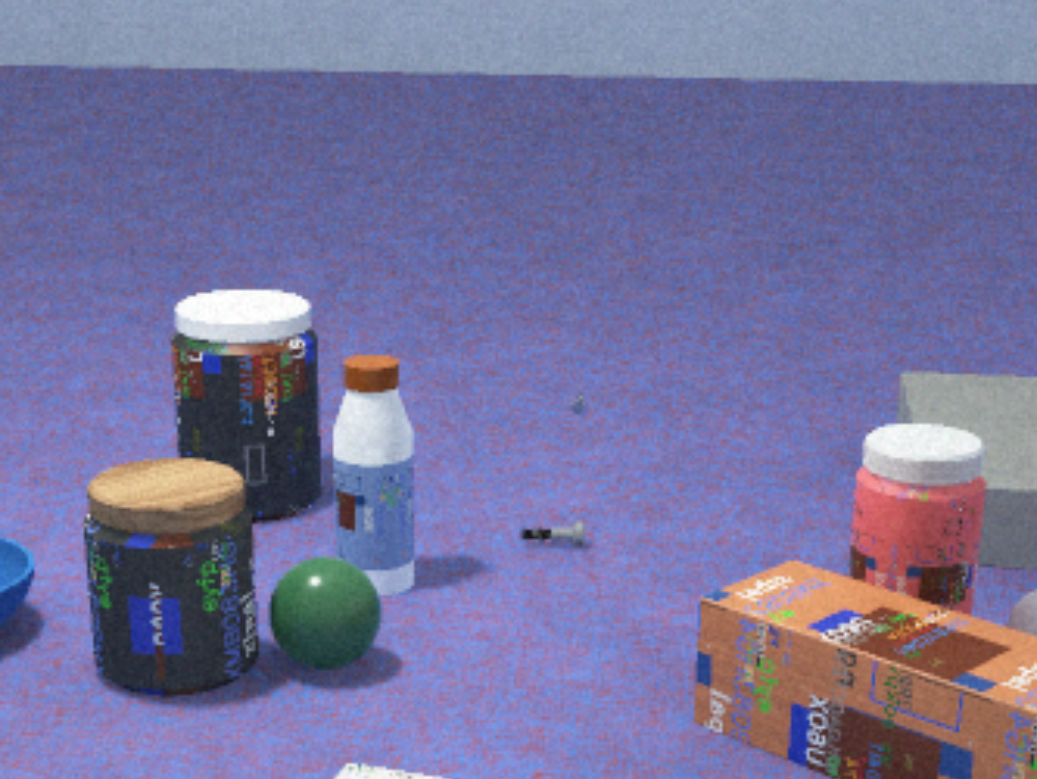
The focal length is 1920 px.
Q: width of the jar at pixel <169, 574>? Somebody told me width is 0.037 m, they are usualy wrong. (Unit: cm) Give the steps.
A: Depth: about 93.5 cm
Opposite edges: (90, 580), (255, 572)
Size in pixels = sqrt((255 - 90)^2 + (580 - 572)^2) = 165 px
True size = depth * size in pixels / focal length = 93.5 * 165 / 1920 = 8.0 cm
